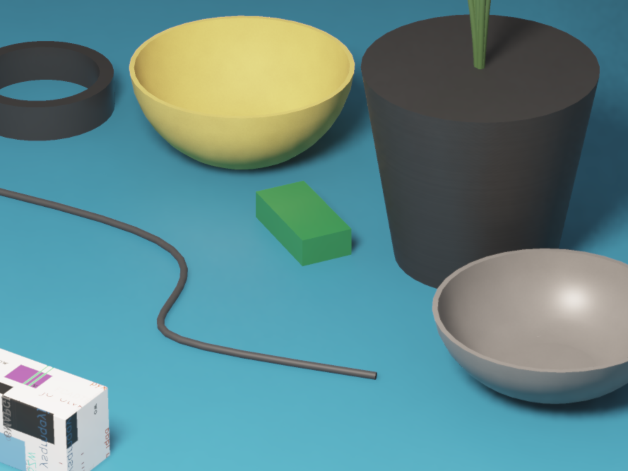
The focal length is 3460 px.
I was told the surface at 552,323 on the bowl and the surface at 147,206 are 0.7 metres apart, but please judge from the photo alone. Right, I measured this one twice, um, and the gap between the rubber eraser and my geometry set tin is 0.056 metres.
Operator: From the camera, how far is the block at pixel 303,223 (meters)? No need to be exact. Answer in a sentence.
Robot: Its depth is about 2.1 metres.
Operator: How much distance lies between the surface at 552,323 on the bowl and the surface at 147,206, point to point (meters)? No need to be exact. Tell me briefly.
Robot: Roughly 0.3 metres.
